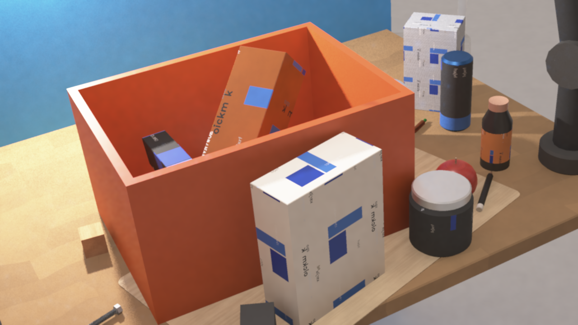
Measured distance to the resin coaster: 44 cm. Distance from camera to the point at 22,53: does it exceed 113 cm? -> yes
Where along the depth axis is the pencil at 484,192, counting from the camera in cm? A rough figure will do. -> Looks like 123 cm.
